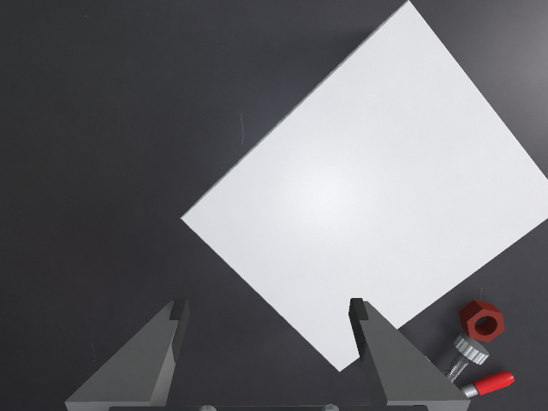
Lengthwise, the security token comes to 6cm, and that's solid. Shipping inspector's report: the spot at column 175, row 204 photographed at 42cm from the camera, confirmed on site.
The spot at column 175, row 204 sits 42cm from the camera.
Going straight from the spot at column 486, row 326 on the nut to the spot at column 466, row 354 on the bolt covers 5cm.
